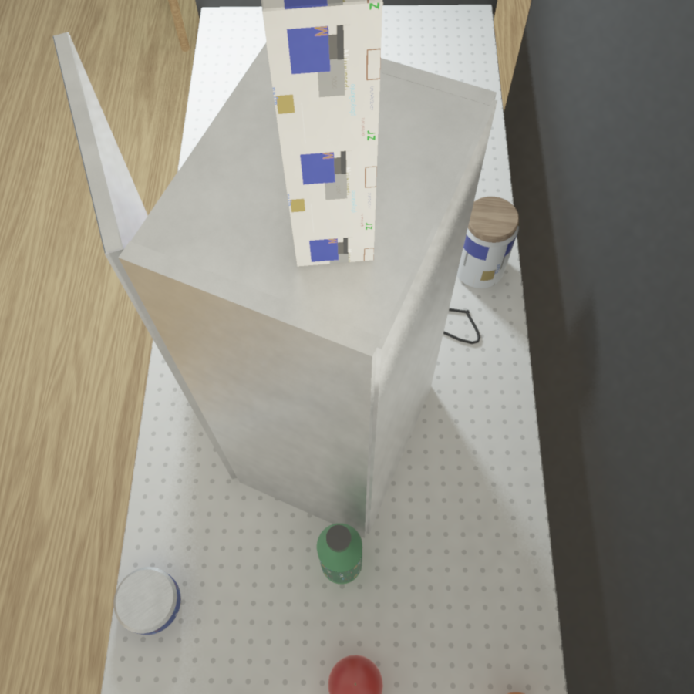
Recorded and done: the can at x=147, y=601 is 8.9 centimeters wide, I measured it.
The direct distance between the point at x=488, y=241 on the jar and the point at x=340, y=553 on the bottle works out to 51.3 centimeters.
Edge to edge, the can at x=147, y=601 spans 8.9 centimeters.
